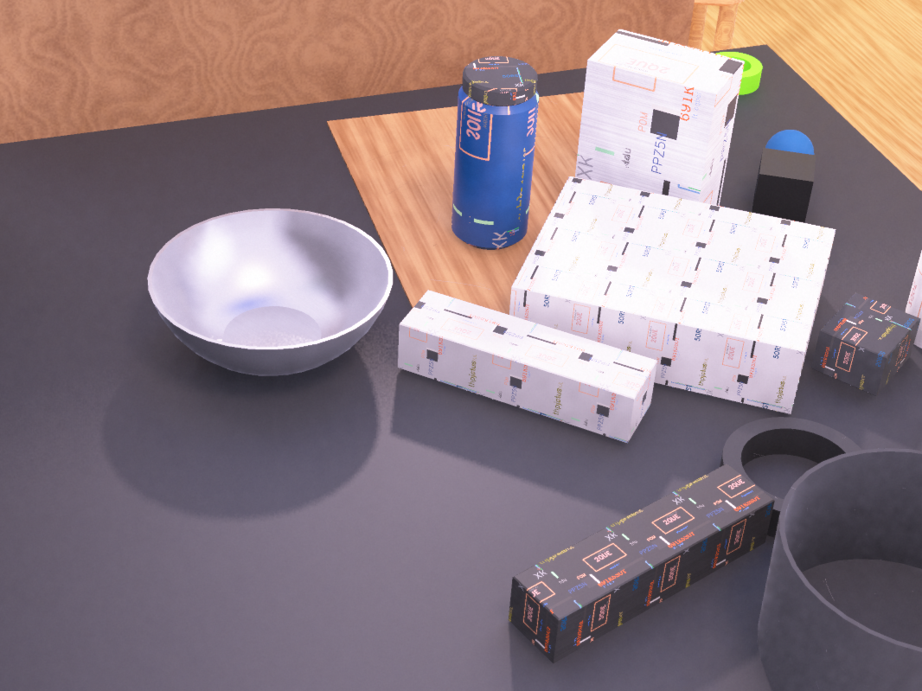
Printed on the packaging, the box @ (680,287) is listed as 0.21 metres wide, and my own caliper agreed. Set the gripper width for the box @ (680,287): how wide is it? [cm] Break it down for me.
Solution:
True size ≈ 21.0 cm, as given
Answer: 21.0 cm
